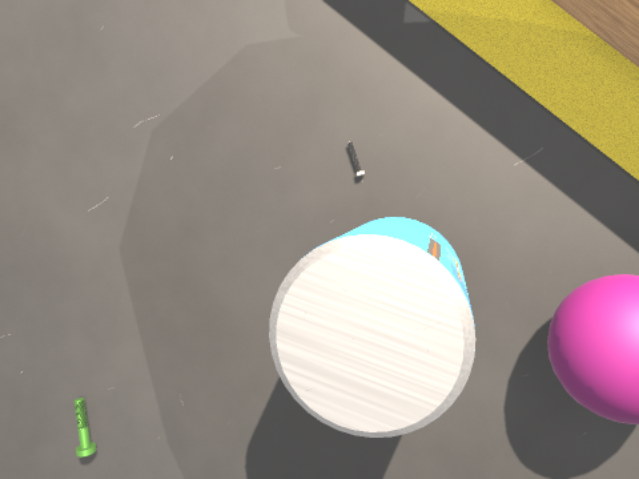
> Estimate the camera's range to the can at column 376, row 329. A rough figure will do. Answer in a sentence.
The z-distance from the camera to the can at column 376, row 329 is 18 cm.
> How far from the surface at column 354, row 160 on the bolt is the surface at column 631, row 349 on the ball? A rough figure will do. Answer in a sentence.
Taking depth into account, the surface at column 631, row 349 on the ball and the surface at column 354, row 160 on the bolt are 16 cm apart.
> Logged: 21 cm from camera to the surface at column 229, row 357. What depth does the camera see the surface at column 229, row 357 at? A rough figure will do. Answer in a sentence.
The distance between the lens and the surface at column 229, row 357 is 21 cm.
